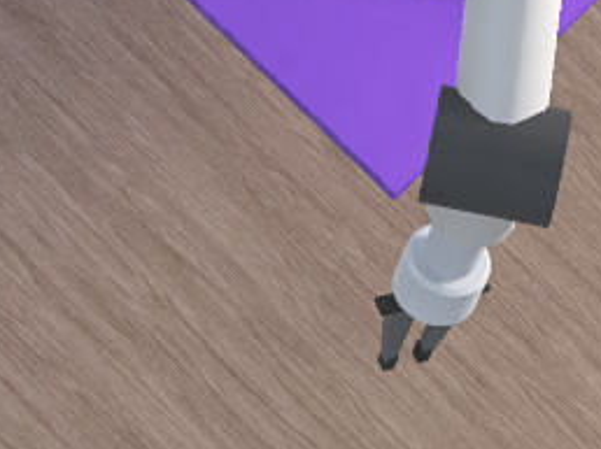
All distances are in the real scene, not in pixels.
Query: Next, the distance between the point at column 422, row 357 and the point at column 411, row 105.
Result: 38 cm
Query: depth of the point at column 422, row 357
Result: 341 cm
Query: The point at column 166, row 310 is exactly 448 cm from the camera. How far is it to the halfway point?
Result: 224 cm
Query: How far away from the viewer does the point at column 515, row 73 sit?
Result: 315 cm
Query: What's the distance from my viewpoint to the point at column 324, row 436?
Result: 446 cm
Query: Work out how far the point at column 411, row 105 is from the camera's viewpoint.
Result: 373 cm
